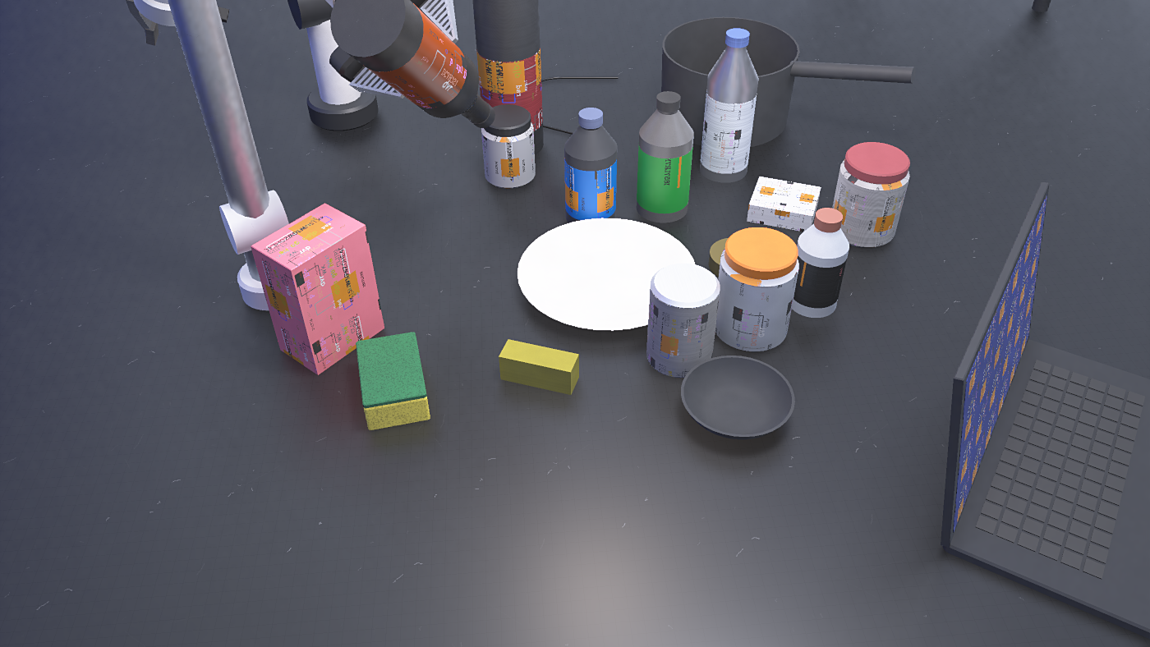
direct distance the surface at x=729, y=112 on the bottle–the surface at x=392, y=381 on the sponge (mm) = 592
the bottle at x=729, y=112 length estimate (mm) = 211
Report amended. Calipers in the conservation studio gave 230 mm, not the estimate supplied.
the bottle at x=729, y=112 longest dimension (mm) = 230
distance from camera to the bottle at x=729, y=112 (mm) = 1417
